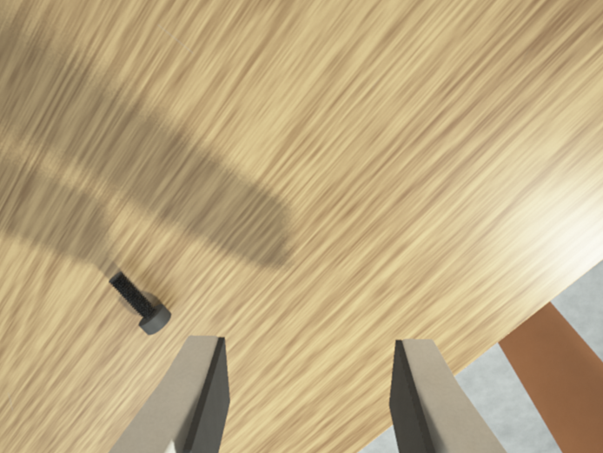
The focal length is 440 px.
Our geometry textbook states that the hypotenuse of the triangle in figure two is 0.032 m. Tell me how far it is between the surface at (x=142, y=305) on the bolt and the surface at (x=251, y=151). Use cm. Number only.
7
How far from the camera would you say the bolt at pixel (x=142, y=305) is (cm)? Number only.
16
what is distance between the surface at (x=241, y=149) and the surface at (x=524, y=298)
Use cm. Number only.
11.7
